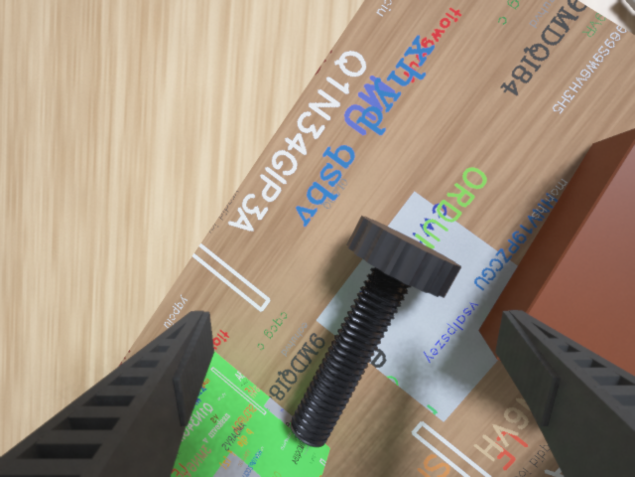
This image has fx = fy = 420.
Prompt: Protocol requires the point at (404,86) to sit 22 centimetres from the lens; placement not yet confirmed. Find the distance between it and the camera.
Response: 16.2 centimetres.

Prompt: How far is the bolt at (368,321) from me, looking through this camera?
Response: 14.4 centimetres.

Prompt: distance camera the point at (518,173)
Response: 15.6 centimetres.

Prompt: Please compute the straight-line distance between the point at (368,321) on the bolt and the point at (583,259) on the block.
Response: 6.8 centimetres.

